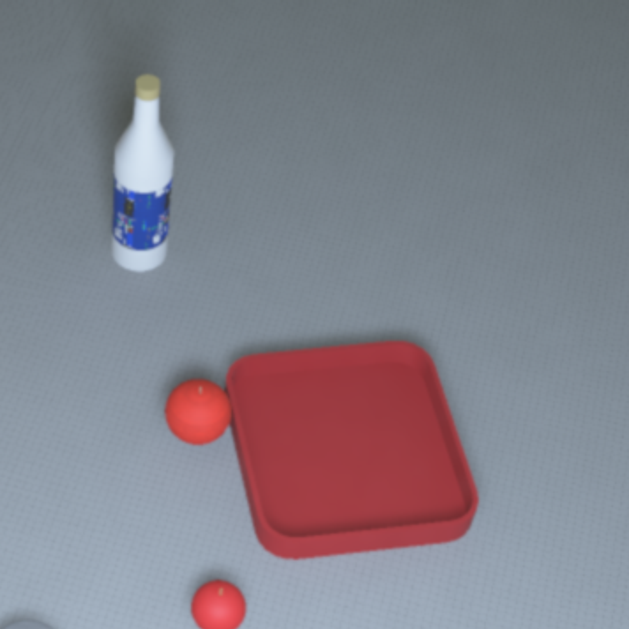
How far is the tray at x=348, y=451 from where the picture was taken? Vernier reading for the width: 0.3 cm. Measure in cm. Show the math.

0.3 cm can't be right, so I'll go by the picture.
True span ≈ 27.8 cm
Opposite edges: (240, 460), (457, 436)
Span in the image = √((457 - 240)² + (460 - 436)²) = 218 px
Focal length ≈ 1640 px
Depth = focal length · true span / span in the image = 1640 · 27.8 / 218 = 209.1 cm
